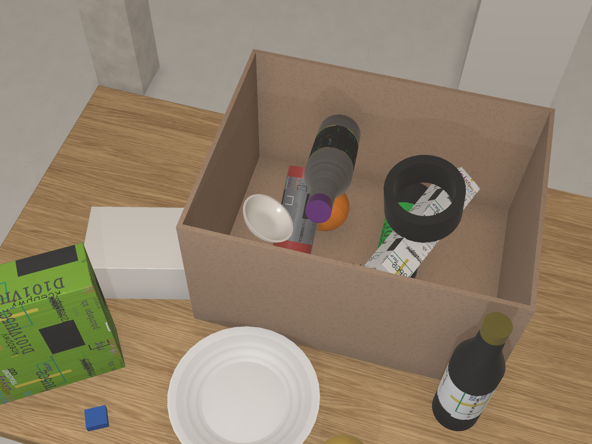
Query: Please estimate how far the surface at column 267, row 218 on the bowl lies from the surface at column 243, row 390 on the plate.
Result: 23 cm
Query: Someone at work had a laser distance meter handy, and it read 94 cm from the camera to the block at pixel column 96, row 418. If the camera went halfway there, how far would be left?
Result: 47 cm
